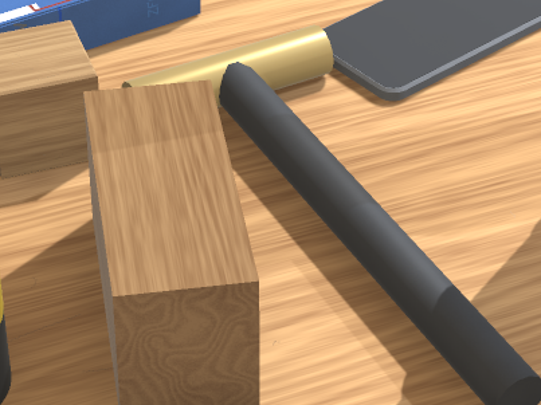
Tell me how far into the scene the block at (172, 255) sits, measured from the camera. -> About 29 inches from the camera.
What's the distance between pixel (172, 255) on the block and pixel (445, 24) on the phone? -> About 12.2 inches, straight-line.
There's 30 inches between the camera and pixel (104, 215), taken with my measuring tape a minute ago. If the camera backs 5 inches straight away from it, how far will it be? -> That would be 35 inches.
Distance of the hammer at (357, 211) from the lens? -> That's 33.2 inches.
